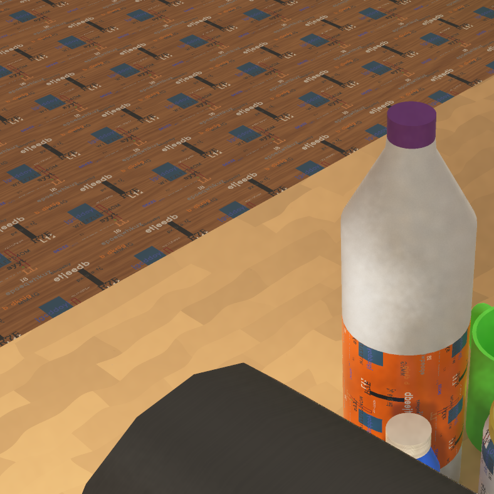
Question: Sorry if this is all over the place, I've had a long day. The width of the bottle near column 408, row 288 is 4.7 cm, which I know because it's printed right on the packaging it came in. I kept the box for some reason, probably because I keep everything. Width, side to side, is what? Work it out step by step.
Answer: Actual span = 4.7 cm (your figure)
Answer: 4.7 cm
